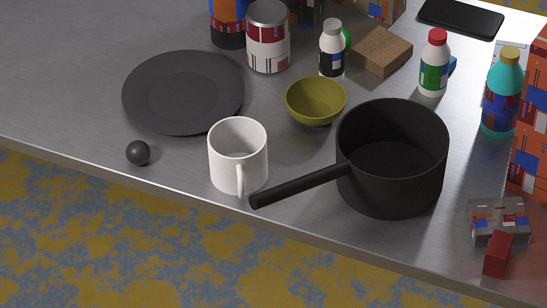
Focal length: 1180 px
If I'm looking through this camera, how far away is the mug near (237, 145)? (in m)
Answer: 1.86
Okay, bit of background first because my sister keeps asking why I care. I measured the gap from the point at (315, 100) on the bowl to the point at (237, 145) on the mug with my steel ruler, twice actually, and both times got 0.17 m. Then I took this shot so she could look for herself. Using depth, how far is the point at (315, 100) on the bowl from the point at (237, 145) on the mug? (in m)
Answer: 0.17
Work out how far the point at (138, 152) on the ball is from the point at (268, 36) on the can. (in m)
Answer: 0.29
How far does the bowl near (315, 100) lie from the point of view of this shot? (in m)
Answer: 1.94
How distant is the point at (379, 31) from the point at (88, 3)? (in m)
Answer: 0.53
